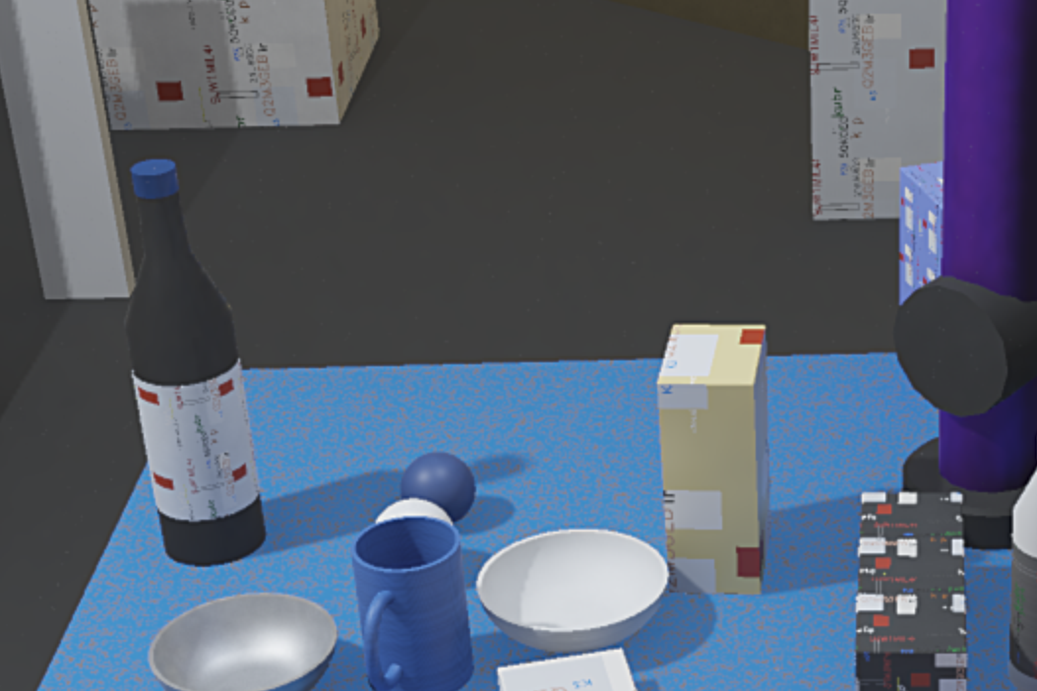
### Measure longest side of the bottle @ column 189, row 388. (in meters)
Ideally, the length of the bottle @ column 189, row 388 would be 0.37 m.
close to 0.31 m

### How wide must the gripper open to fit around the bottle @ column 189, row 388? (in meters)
Around 0.07 m across.

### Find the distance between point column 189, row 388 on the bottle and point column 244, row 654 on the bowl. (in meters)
I get 0.2 m.

